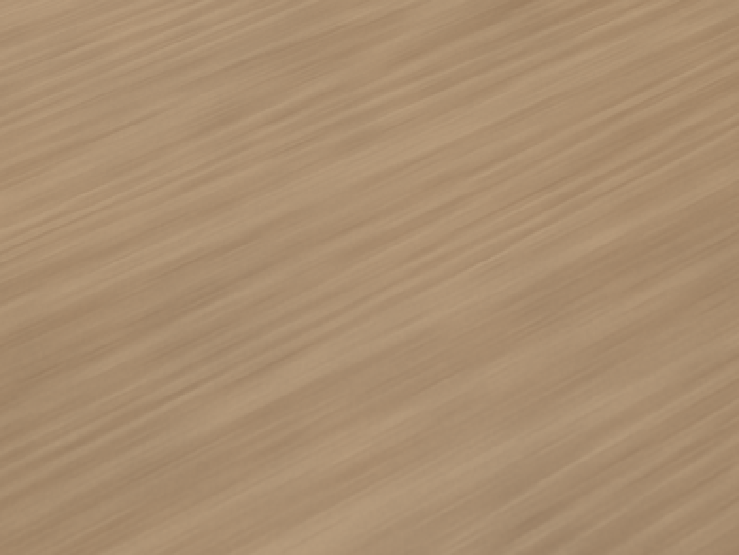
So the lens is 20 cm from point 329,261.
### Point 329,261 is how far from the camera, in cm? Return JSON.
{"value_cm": 20}

